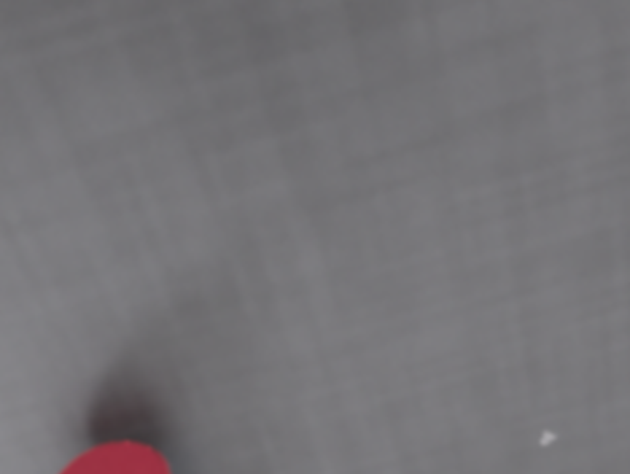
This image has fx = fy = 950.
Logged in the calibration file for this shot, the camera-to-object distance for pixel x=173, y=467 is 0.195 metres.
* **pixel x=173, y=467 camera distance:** 0.195 metres
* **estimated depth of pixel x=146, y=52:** 0.153 metres
